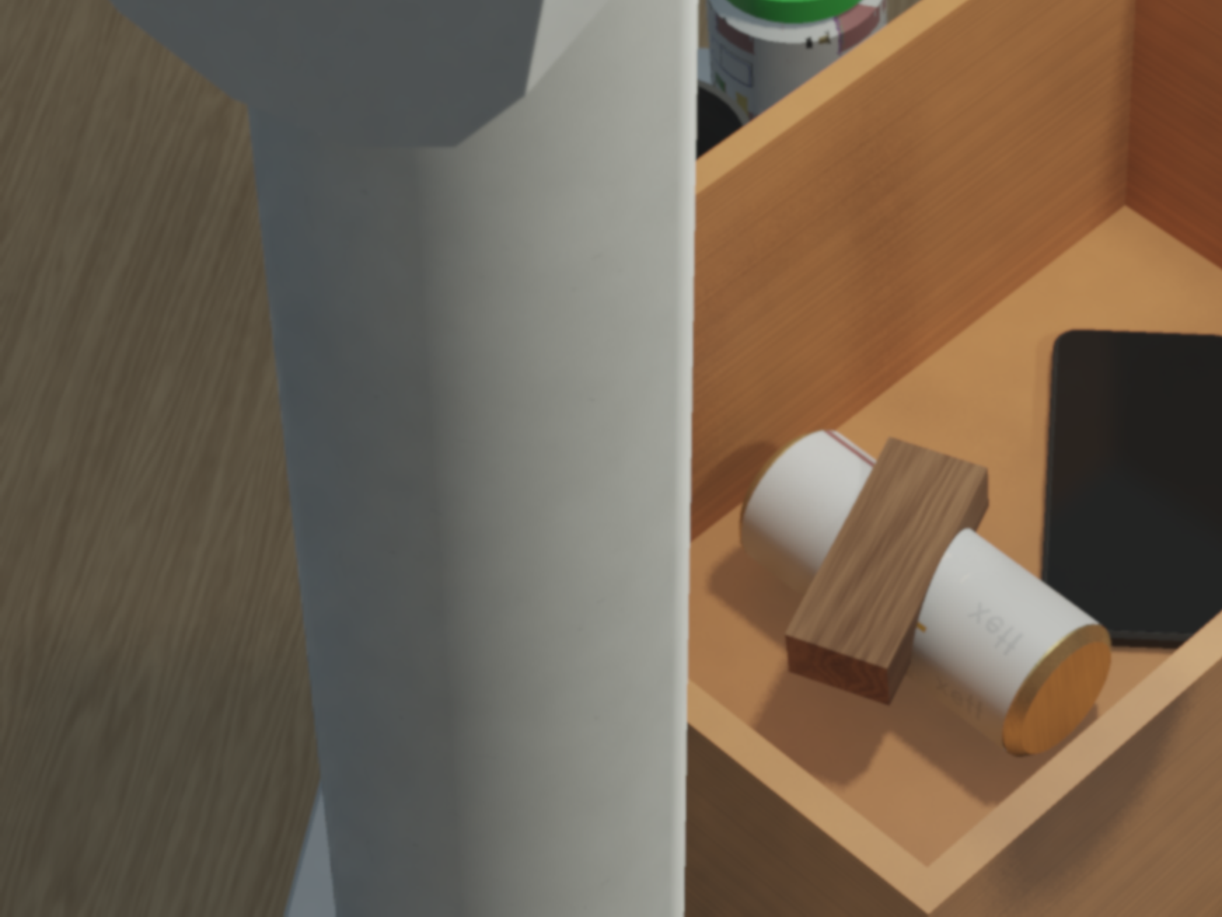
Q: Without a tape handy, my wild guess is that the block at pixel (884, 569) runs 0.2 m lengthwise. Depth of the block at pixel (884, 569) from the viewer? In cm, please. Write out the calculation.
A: Real span ~ 9.2 cm
Edge pixels: (829, 685), (944, 454)
Span in the image = sqrt((944 - 829)**2 + (685 - 454)**2) = 258 px
Focal length ~ 3940 px
Depth = focal length * real span / span in the image = 3940 * 9.2 / 258 = 140.5 cm
